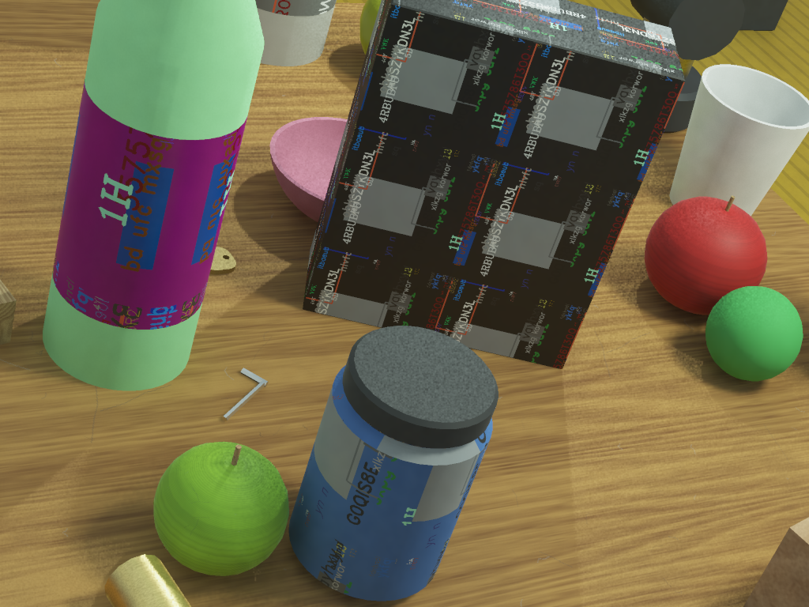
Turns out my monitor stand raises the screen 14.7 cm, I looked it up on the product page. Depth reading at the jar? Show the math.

Real size ~ 7.1 cm
Edges: (318, 433), (468, 493)
Size in pixels = sqrt((468 - 318)**2 + (493 - 433)**2) = 162 px
Focal length ~ 1530 px
Distance = focal length * real size / size in pixels = 1530 * 7.1 / 162 = 67.1 cm
